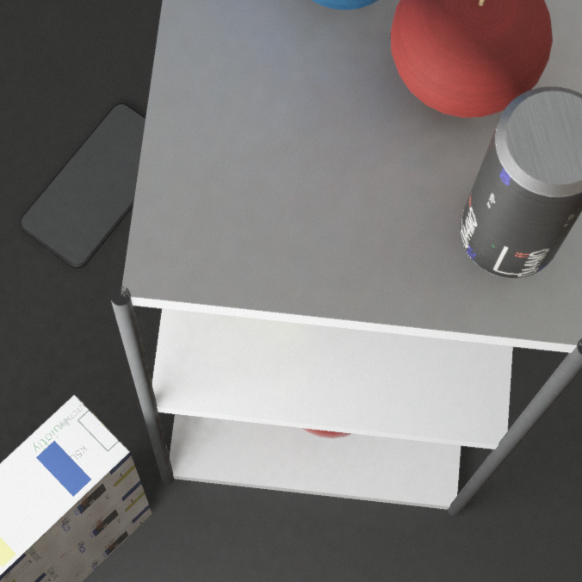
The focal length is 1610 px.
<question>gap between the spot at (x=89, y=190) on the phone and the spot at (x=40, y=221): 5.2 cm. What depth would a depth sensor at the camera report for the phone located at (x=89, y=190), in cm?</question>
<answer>Roughly 142.2 cm.</answer>
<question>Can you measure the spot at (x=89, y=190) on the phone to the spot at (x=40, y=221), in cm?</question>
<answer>5.2 cm.</answer>
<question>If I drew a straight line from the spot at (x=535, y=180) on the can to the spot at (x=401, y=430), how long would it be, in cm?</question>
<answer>Roughly 40.3 cm.</answer>
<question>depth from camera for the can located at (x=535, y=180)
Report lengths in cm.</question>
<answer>Roughly 71.5 cm.</answer>
